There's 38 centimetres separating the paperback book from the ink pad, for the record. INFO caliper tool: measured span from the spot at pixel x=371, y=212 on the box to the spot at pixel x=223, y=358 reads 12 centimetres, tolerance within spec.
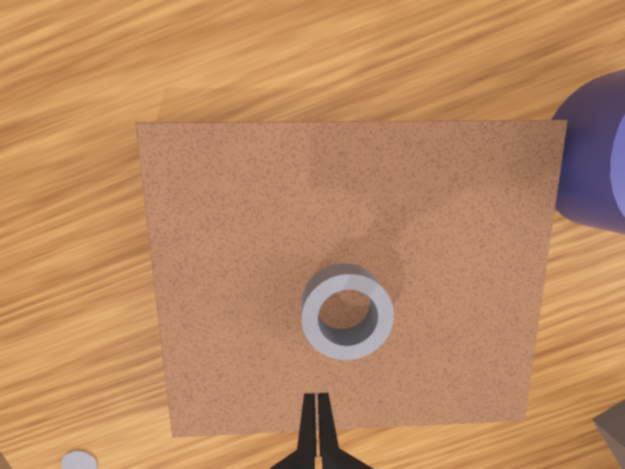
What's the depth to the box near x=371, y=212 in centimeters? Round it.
The depth is 18 centimetres.
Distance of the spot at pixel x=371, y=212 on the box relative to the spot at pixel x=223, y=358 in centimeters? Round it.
According to the information above, 12 centimetres.
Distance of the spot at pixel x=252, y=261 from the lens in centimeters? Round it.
It's 18 centimetres away.
